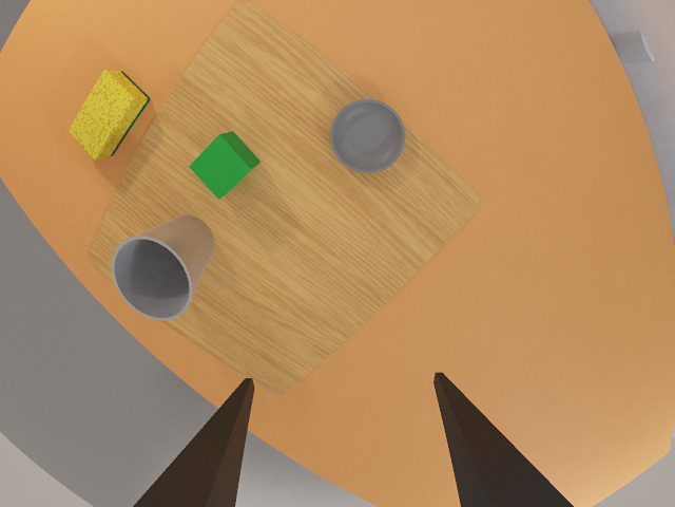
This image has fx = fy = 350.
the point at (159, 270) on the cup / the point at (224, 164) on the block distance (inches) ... 5.8
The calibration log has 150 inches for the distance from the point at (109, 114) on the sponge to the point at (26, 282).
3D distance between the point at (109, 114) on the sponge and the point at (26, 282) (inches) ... 150
